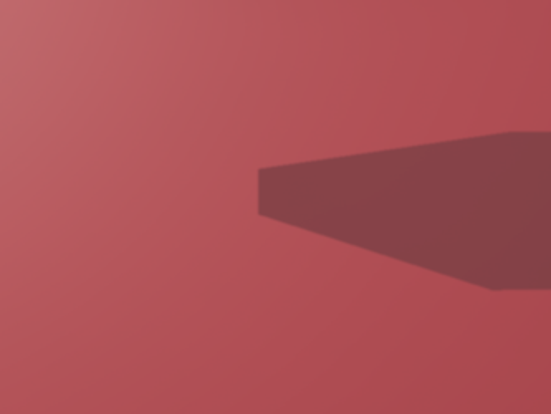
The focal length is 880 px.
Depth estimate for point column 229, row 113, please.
about 21.6 cm
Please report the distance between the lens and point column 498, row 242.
about 23.4 cm
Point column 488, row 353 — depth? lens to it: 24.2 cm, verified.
24.2 cm
